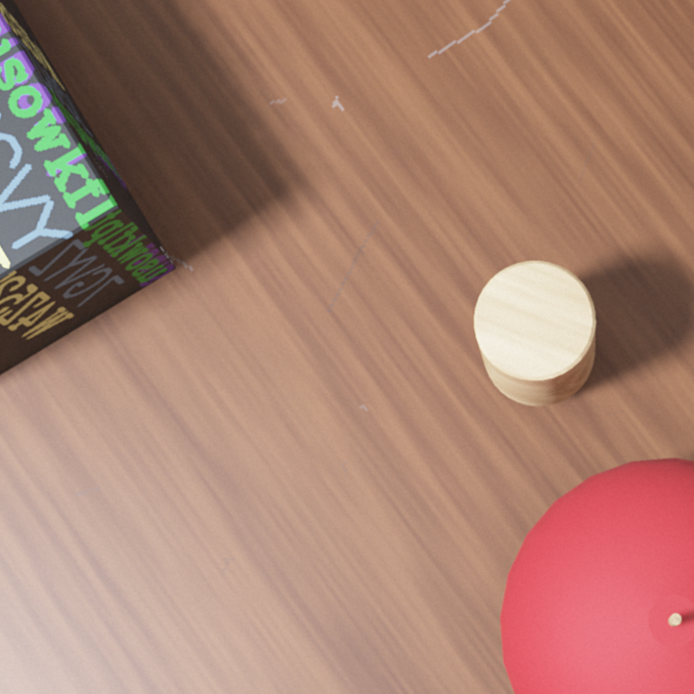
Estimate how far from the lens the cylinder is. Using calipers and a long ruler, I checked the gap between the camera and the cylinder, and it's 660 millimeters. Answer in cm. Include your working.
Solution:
Distance from the camera = 66.0 cm (given)
There's nothing to calculate: the depth is 66.0 cm.
